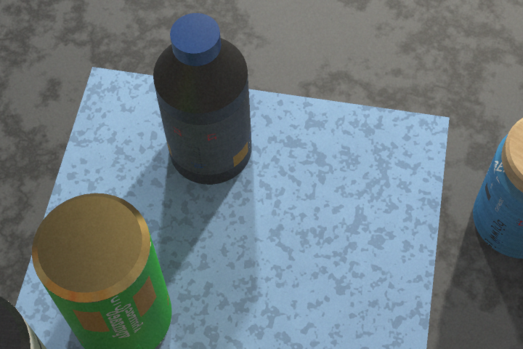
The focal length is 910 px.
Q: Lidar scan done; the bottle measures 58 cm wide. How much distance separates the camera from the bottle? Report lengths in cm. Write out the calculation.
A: 58 cm can't be right, so I'll go by the picture.
Real size ≈ 5.8 cm
Endpoints: (158, 102), (248, 95)
Apparent size = √((248 - 158)² + (102 - 95)²) = 90 px
Depth = focal length × real size / apparent size = 910 × 5.8 / 90 = 58.6 cm
